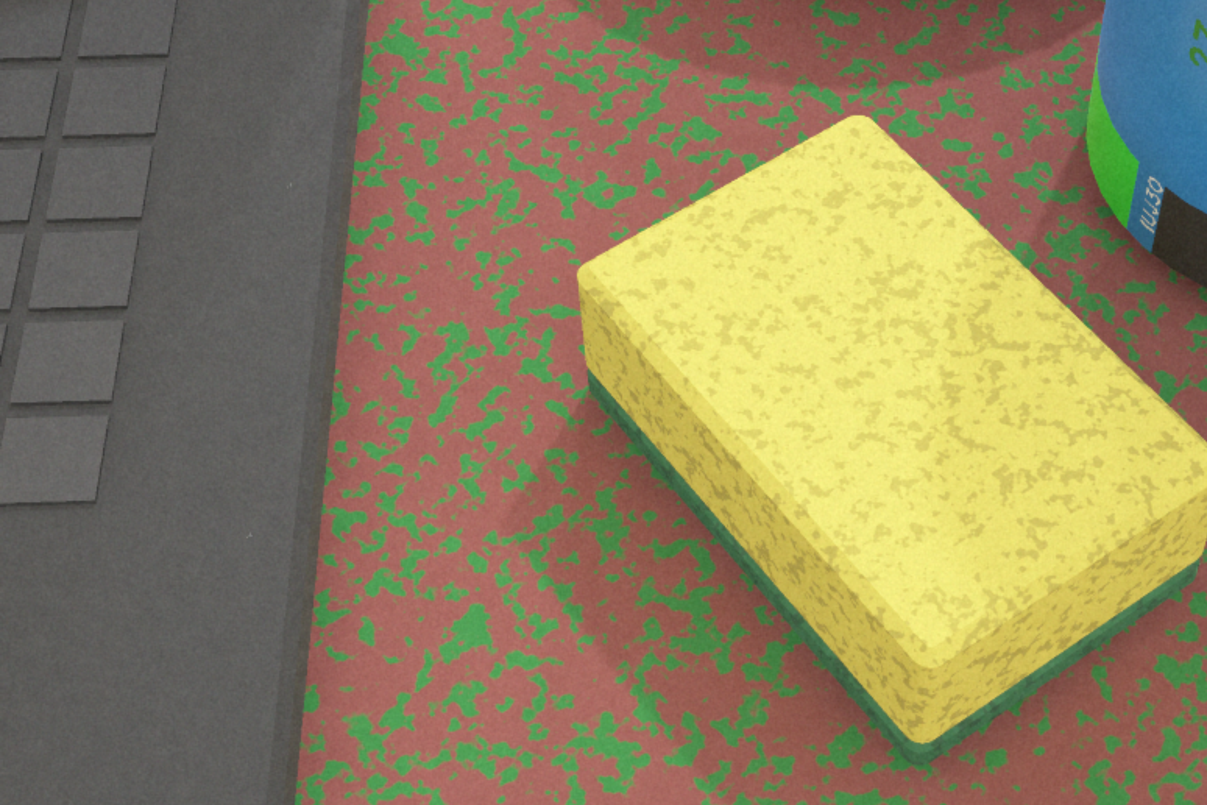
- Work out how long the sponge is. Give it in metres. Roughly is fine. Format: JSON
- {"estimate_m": 0.09}
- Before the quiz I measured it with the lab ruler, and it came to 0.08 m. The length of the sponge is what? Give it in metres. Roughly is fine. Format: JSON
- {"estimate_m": 0.08}
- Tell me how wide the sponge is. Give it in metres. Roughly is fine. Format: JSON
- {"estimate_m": 0.06}
